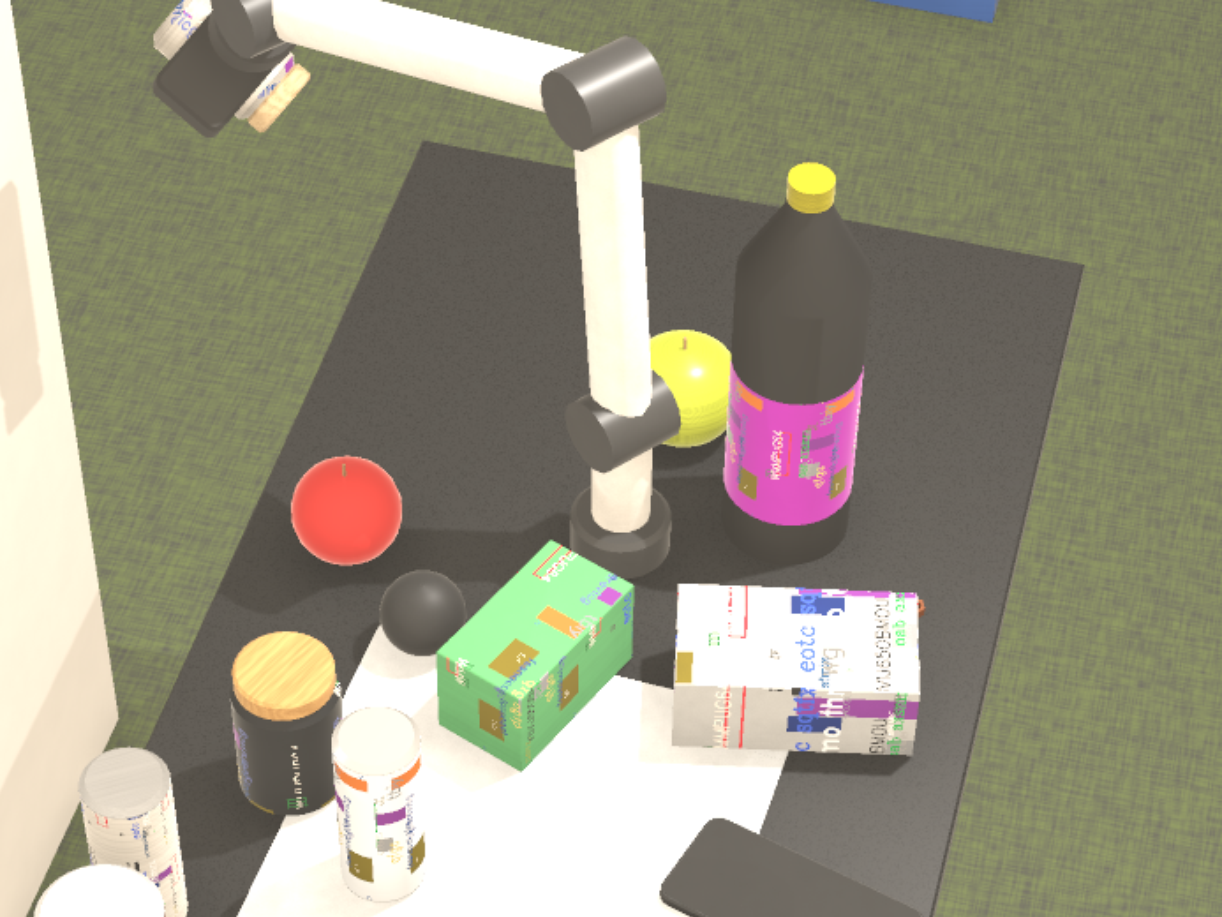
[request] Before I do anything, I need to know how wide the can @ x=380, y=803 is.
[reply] Roughly 0.05 m.
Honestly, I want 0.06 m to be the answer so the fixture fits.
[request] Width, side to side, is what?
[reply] Roughly 0.05 m.
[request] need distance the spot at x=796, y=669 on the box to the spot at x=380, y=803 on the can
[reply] Roughly 0.3 m.
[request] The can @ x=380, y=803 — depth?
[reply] Roughly 1.95 m.
